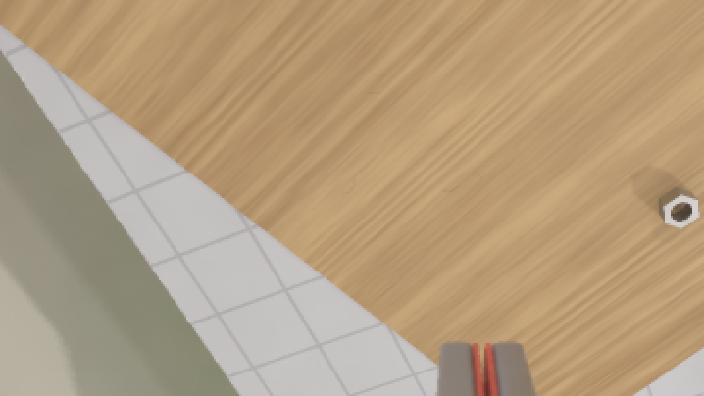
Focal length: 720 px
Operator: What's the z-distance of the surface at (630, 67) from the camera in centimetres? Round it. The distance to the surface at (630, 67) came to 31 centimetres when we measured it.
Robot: 31
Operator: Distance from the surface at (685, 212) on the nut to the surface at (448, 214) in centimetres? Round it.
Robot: 12
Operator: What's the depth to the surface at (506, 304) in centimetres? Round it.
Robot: 37
